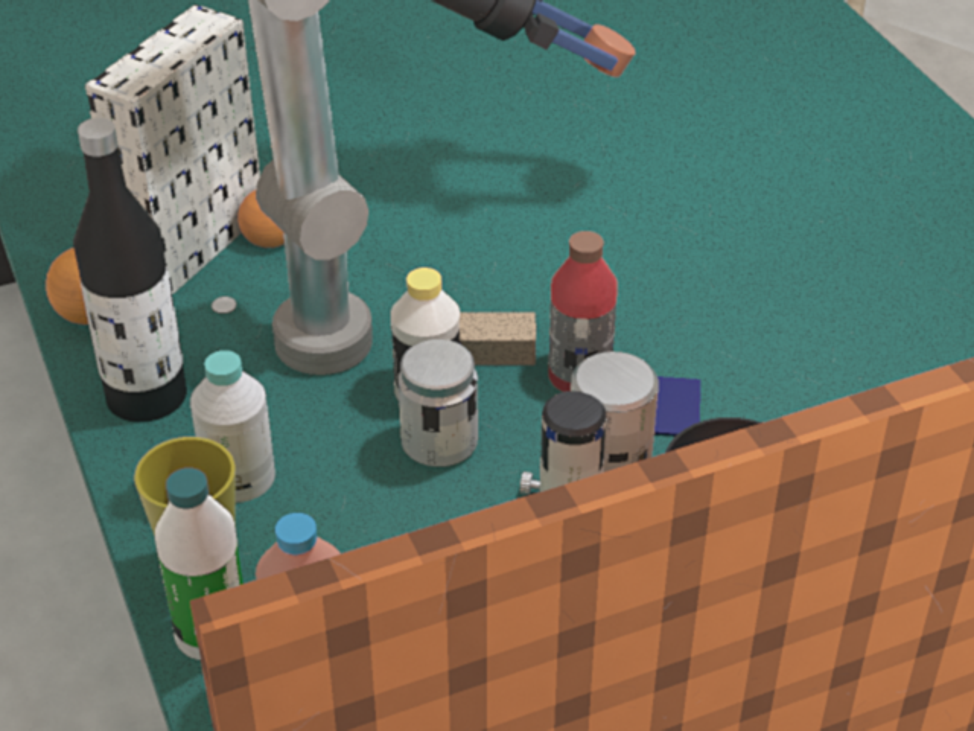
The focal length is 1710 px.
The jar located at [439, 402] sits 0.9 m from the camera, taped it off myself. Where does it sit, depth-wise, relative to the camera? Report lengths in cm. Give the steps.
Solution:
Depth = 90.0 cm (from the question)
There's nothing to calculate: the depth is 90.0 cm.
